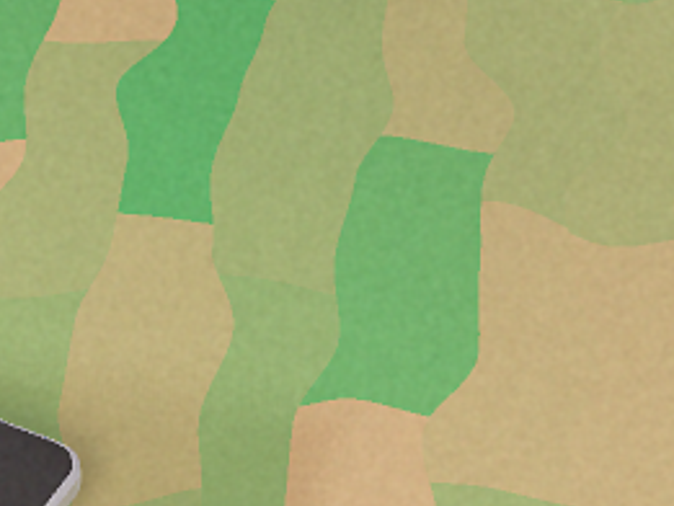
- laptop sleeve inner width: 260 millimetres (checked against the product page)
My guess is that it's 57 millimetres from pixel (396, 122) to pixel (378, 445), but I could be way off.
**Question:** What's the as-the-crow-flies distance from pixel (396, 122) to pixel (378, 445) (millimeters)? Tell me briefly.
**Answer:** Close to 131 millimetres.

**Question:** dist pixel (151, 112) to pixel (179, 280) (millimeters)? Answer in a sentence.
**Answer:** It's about 72 millimetres.

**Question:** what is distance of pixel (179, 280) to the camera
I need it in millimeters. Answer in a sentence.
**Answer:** It's 990 millimetres away.

